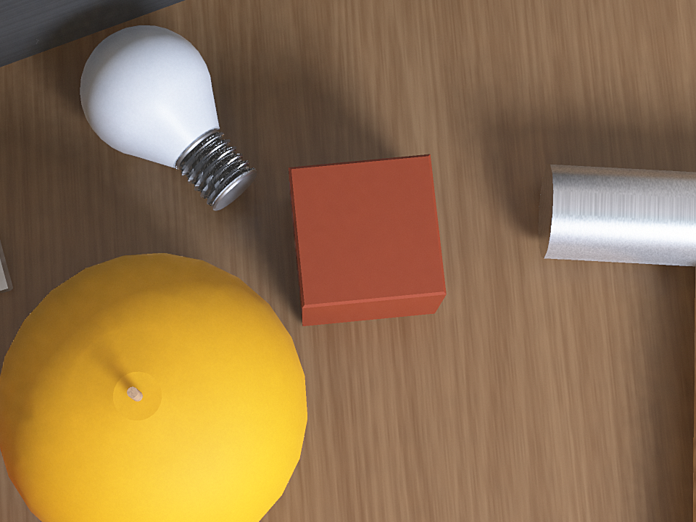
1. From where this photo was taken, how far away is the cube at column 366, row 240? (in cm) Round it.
40
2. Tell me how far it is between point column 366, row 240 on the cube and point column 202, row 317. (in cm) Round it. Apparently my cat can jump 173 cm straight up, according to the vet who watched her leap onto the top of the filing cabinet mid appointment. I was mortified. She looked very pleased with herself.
6
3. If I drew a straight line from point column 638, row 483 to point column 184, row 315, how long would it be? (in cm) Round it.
15
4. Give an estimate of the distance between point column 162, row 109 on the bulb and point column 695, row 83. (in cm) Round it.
16
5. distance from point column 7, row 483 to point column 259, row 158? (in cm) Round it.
12
